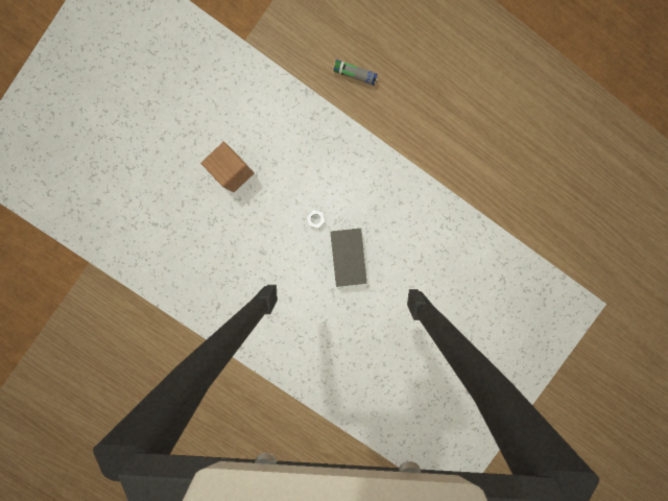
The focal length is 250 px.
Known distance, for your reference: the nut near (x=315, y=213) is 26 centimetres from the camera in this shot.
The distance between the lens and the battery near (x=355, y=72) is 25.4 centimetres.
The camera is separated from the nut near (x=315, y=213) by 26 centimetres.
